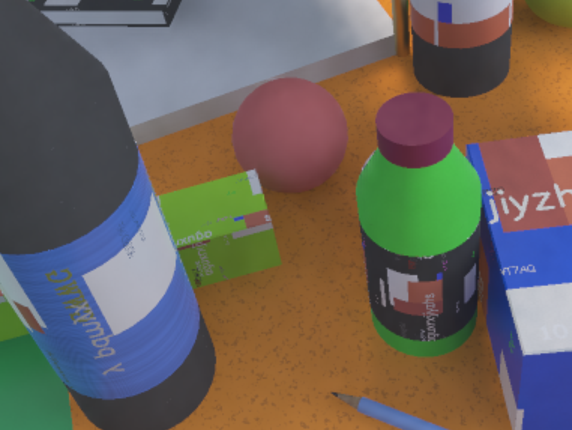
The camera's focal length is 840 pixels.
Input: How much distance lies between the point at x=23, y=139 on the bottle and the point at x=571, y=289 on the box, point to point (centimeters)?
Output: Roughly 22.4 centimetres.
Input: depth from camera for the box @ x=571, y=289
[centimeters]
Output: Roughly 35.4 centimetres.
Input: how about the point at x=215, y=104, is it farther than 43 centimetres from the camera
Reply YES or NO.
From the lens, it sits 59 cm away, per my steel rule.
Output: YES.
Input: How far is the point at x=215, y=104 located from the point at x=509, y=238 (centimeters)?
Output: Roughly 25.7 centimetres.
